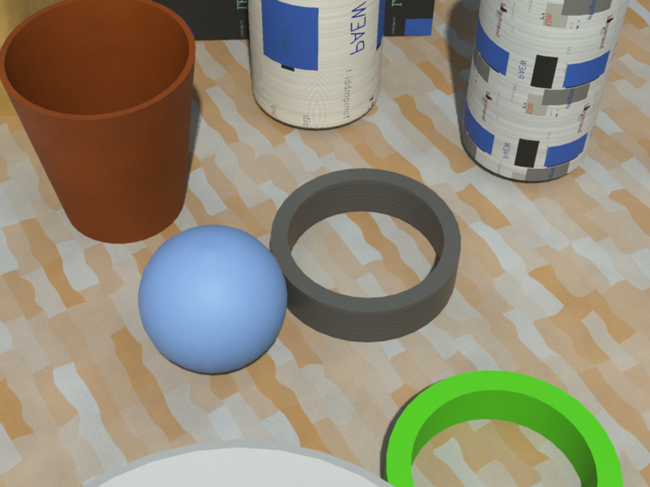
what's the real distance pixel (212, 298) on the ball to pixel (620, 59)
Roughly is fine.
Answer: 33 cm.
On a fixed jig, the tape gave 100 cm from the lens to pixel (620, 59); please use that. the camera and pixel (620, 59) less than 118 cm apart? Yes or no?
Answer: Yes.
